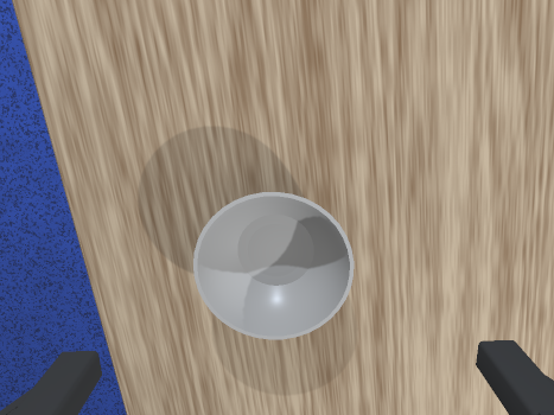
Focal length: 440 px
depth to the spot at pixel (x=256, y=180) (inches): 13
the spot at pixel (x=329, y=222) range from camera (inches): 12
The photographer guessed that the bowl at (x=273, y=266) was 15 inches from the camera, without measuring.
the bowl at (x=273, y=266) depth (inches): 14
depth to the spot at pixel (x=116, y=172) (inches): 14
